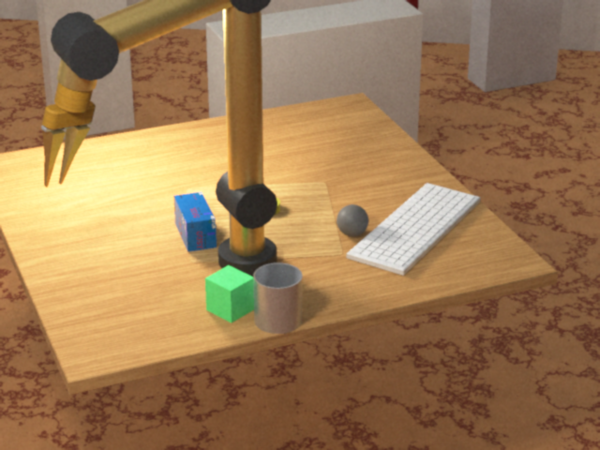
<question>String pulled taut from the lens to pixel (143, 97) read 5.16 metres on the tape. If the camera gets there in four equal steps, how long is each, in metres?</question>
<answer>1.29</answer>
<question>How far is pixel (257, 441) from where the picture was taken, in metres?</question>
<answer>3.38</answer>
